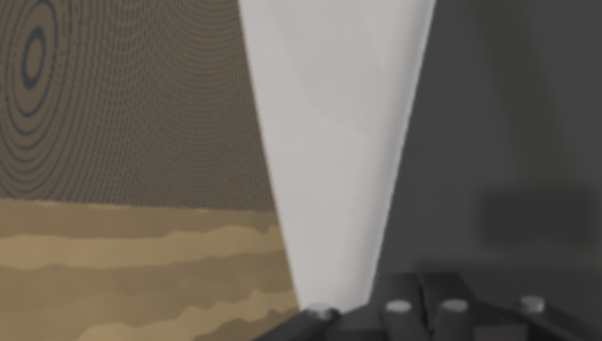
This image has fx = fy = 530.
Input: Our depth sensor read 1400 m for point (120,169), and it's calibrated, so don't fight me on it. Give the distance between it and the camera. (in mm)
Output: It looks closer to 1415 mm, so I'd double-check that 1400 m.
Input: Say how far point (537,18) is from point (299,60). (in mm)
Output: About 78 mm.
